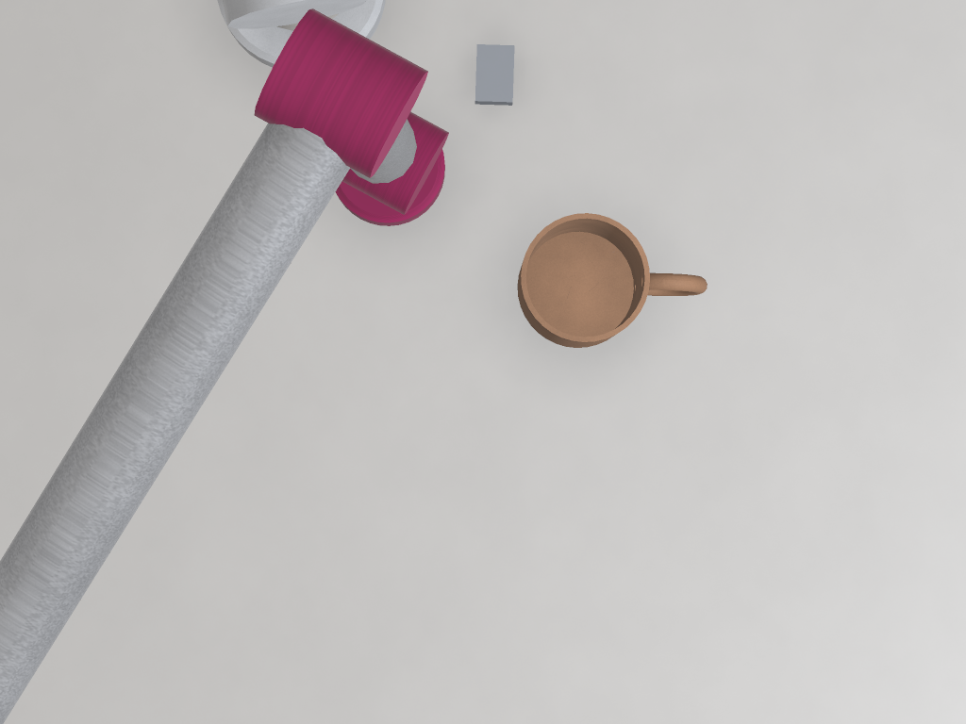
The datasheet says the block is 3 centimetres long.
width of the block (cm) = 2
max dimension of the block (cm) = 3
